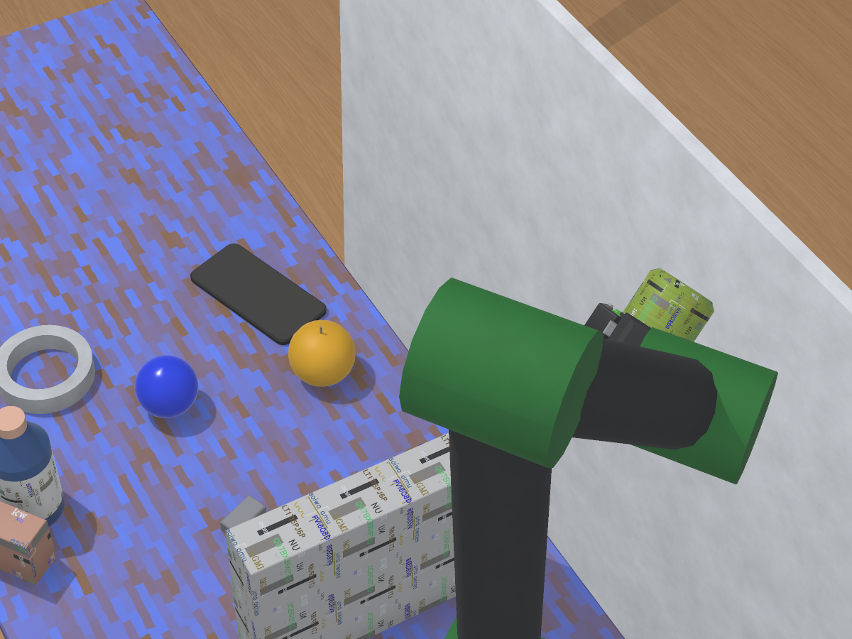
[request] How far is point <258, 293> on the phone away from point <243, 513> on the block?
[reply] 31 cm
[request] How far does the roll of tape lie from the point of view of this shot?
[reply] 170 cm
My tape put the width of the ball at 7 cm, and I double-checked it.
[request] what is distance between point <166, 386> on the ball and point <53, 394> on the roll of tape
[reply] 14 cm
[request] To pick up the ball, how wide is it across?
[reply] 7 cm
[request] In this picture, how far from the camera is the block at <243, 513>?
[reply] 173 cm
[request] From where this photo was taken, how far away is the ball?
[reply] 178 cm
